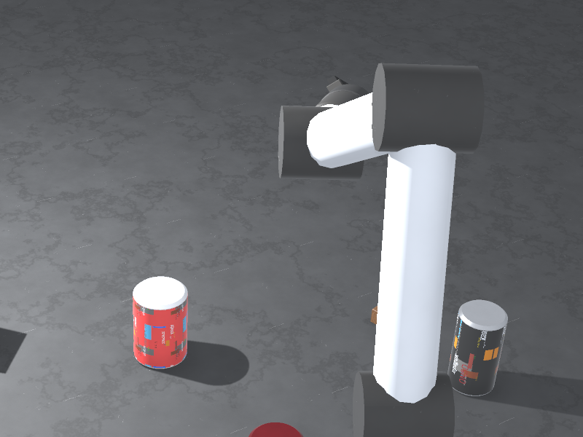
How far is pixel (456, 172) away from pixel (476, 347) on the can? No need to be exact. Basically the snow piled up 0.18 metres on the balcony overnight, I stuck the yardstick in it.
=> 0.63 metres
